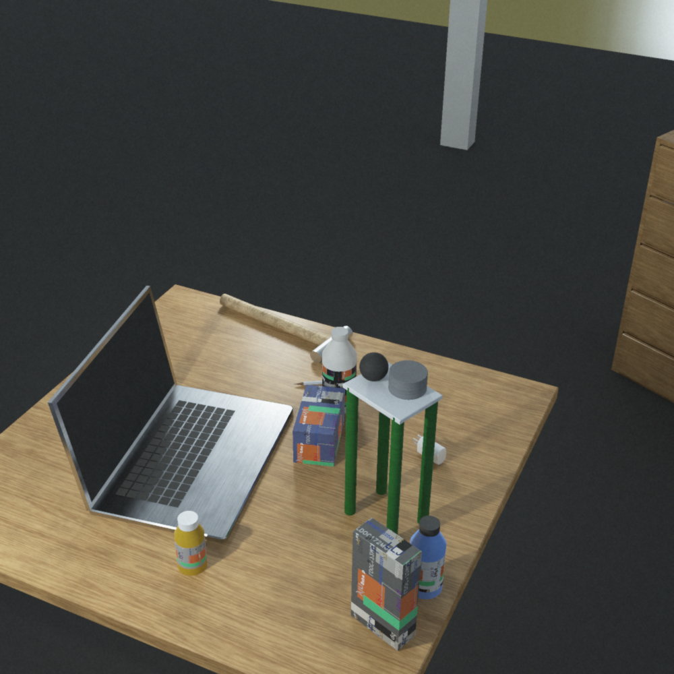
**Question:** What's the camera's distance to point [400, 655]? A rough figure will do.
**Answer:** ~1.4 m

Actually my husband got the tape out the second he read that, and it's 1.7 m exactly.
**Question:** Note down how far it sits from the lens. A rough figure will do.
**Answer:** 1.7 m

